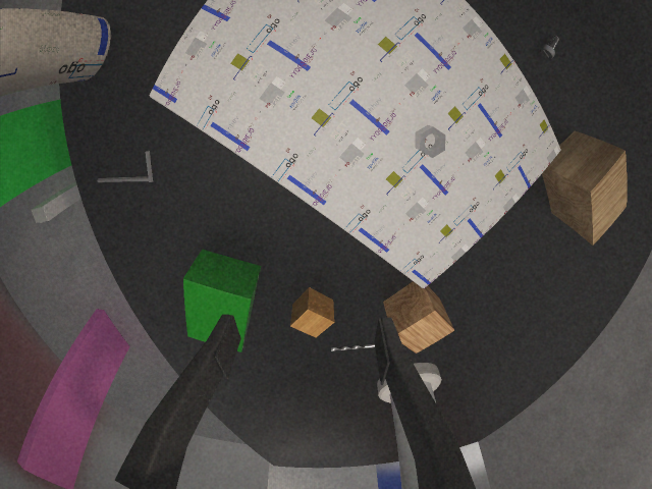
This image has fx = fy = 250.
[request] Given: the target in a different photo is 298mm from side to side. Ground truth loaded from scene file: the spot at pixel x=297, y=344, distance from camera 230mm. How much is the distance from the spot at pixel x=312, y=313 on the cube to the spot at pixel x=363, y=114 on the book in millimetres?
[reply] ~130mm
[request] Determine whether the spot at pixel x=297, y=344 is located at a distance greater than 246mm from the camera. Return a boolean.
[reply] False
